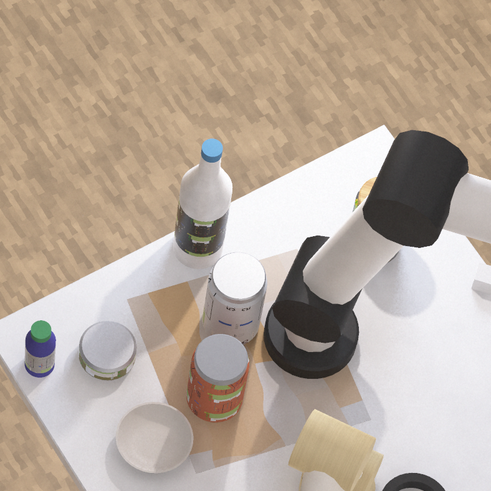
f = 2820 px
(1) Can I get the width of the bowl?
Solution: 0.11 m
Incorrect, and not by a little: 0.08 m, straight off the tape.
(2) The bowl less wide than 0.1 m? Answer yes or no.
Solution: yes
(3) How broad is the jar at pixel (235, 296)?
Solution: 0.06 m
